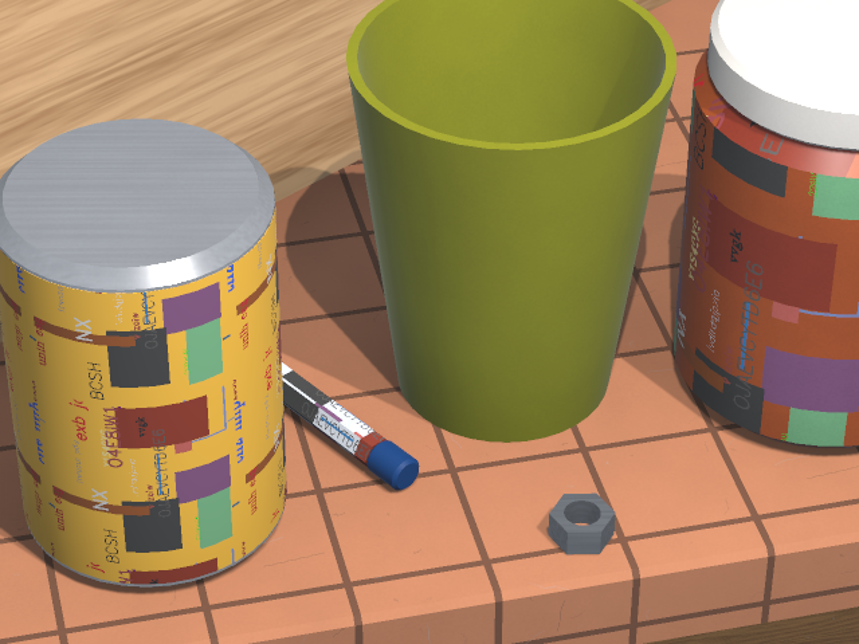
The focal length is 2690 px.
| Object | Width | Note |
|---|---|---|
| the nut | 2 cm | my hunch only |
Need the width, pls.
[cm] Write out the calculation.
Depth ≈ 74.7 cm
Edges: (549, 523), (614, 523)
Span in the image = 614 - 549 = 65 px
Real span = depth * span in the image / focal length = 74.7 * 65 / 2690 = 1.8 cm
